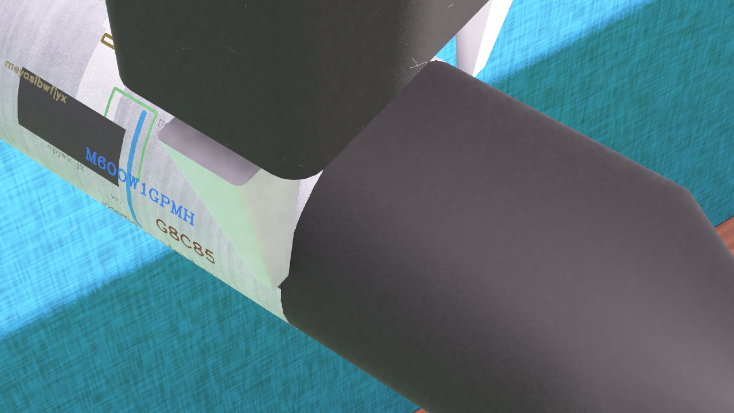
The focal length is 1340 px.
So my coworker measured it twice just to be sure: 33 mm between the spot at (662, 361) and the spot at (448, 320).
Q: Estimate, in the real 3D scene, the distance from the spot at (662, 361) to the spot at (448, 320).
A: 33 mm
